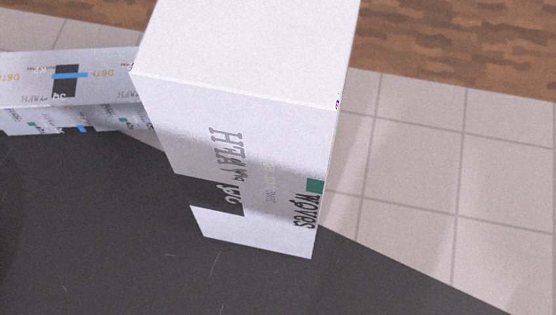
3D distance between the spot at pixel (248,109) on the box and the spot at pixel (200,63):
20 millimeters
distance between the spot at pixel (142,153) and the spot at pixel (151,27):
182 millimeters
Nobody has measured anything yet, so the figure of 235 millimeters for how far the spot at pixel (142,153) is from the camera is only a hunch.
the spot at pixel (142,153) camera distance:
342 millimeters
